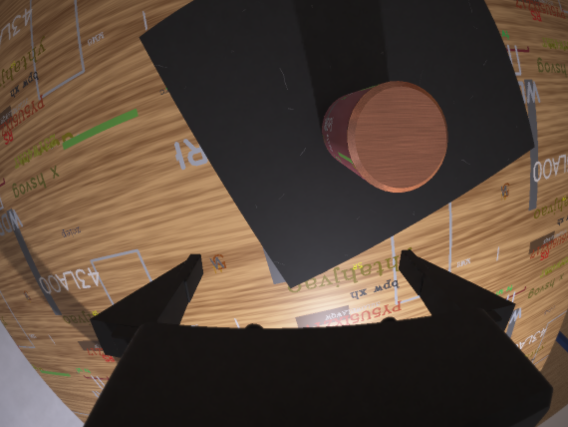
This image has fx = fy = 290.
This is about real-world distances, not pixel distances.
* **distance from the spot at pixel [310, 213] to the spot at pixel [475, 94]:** 238 mm
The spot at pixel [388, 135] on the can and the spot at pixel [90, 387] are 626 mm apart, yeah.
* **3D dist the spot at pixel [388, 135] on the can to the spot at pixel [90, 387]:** 626 mm
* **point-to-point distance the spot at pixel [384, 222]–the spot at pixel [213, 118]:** 205 mm
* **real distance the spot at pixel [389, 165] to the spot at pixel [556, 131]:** 341 mm
